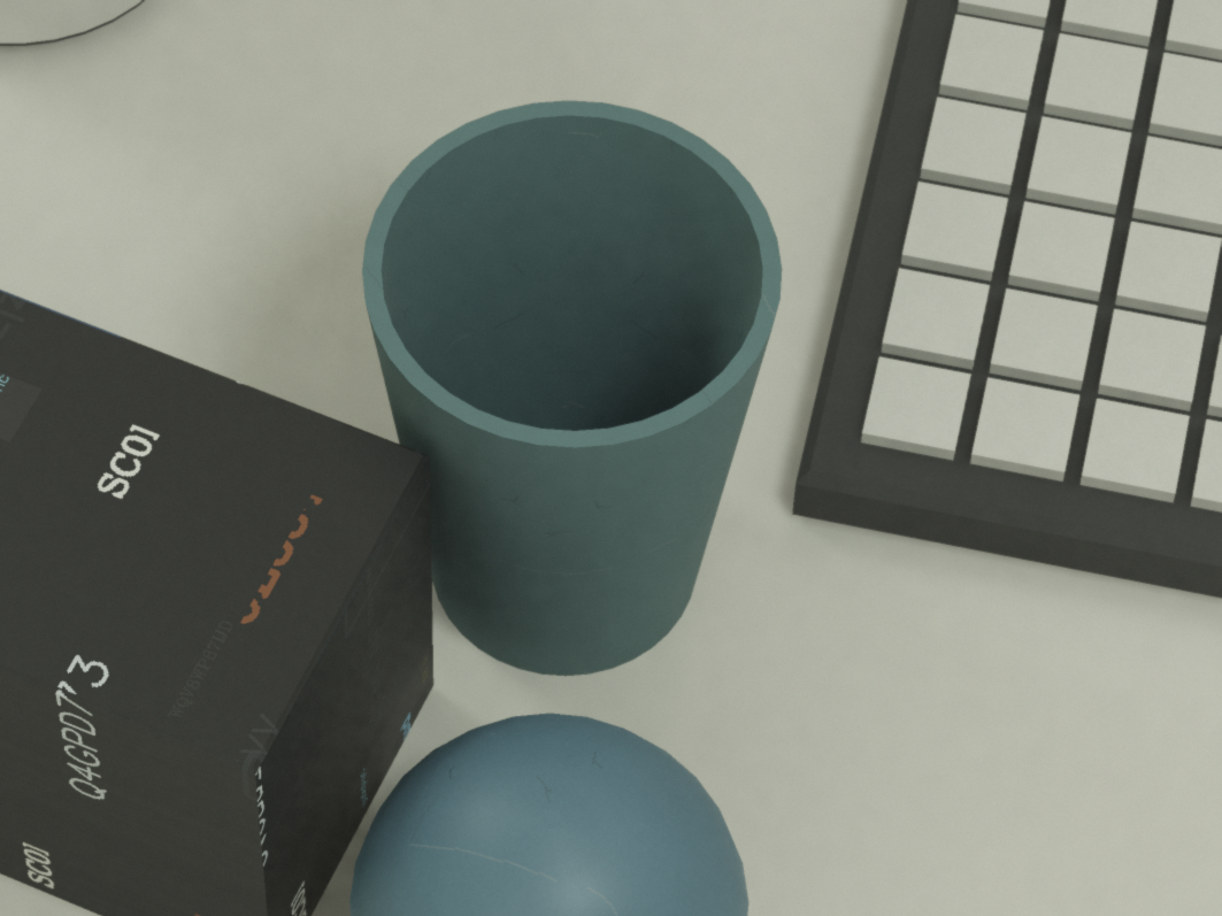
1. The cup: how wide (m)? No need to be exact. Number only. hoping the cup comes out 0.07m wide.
0.06
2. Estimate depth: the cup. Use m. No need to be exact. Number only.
0.8
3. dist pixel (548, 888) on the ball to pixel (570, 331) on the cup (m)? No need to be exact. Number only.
0.12
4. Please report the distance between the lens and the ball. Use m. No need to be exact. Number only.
0.72
